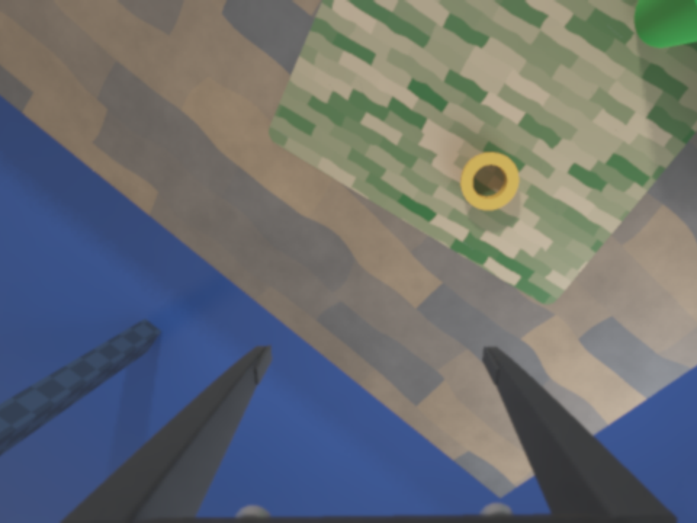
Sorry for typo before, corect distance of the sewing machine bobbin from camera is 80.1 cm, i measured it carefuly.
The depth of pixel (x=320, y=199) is 39.7 cm.
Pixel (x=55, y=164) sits 144.9 cm from the camera.
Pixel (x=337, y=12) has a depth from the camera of 33.8 cm.
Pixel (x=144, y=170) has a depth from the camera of 43.6 cm.
